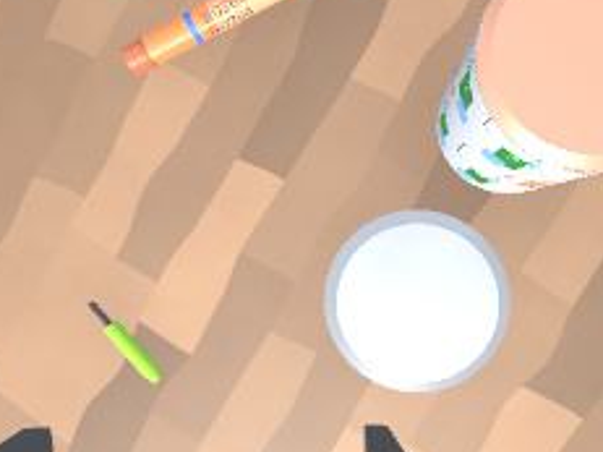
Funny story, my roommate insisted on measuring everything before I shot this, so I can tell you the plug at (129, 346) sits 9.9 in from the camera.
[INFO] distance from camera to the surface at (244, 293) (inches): 9.9
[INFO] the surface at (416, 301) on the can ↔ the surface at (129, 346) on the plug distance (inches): 7
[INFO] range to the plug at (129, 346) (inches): 9.9
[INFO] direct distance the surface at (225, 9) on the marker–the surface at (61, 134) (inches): 4.2
